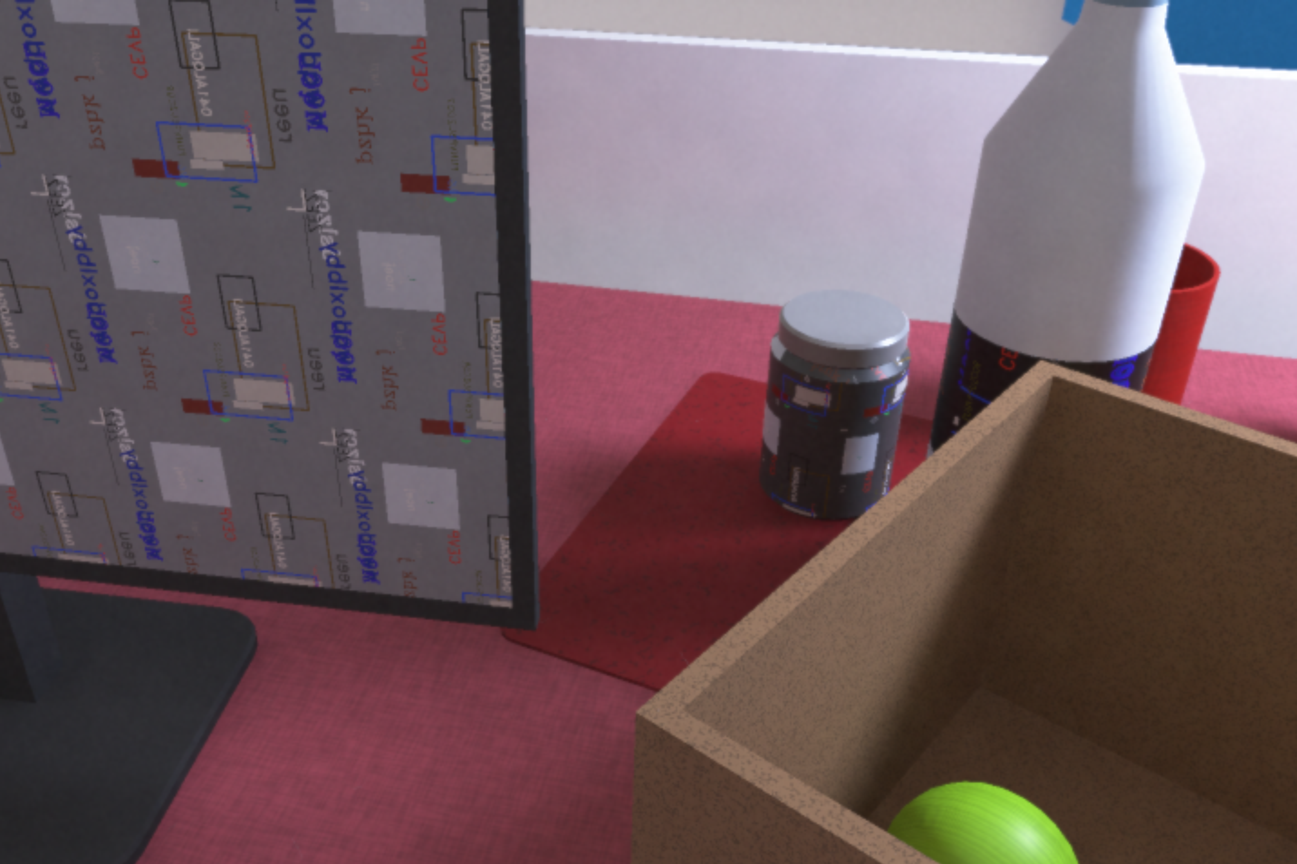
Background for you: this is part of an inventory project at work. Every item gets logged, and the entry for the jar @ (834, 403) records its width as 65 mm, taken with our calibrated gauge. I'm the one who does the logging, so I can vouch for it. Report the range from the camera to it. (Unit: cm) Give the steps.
True size = 6.5 cm (given)
Opposite edges: (766, 394), (899, 415)
Size in pixels = sqrt((899 - 766)^2 + (415 - 394)^2) = 135 px
Focal length ≈ 1220 px
Distance from the camera = focal length * true size / size in pixels = 1220 * 6.5 / 135 = 58.7 cm
